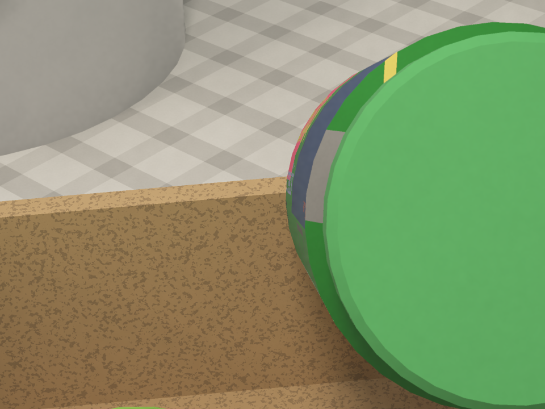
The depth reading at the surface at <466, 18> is 26.6 inches.
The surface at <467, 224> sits 10.9 inches from the camera.
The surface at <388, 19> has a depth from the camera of 26.8 inches.
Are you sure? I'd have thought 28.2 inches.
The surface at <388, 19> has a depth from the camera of 26.8 inches.
